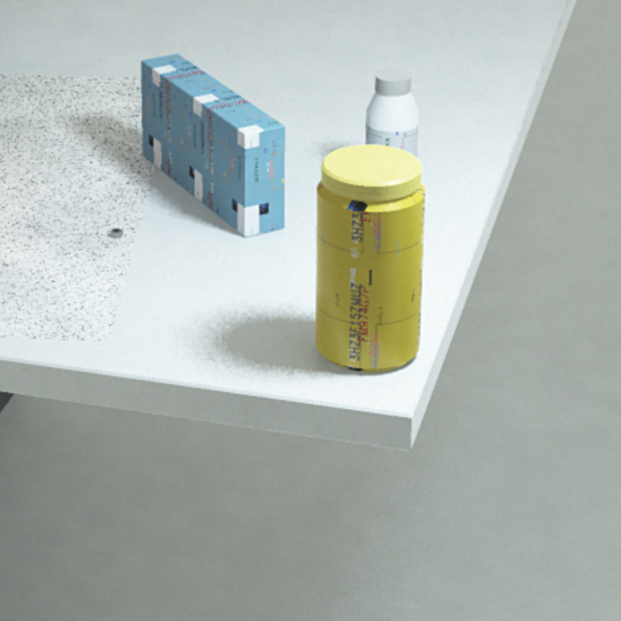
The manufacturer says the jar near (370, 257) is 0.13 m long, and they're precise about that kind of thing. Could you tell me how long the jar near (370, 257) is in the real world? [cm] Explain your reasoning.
Actual span = 13.0 cm (your figure)
There's nothing to calculate: the length is 13.0 cm.
